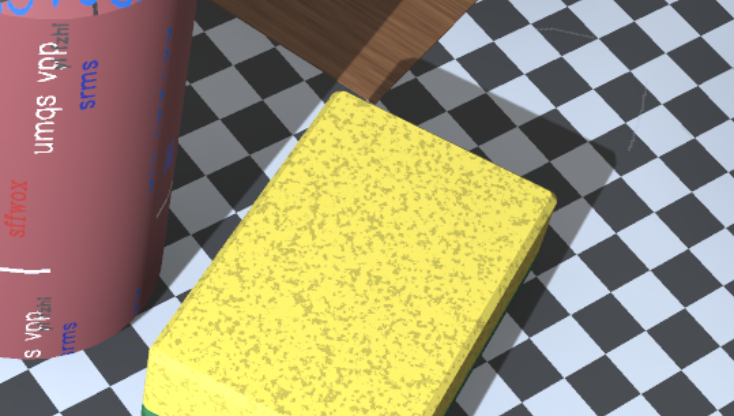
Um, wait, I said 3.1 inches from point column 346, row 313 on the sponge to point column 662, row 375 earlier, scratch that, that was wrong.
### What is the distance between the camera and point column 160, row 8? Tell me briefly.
The camera is 17.3 inches from point column 160, row 8.

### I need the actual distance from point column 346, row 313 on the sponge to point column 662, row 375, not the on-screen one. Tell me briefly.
Somewhere around 3.8 inches.

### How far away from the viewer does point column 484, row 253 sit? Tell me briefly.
Point column 484, row 253 sits about 20.9 inches away.

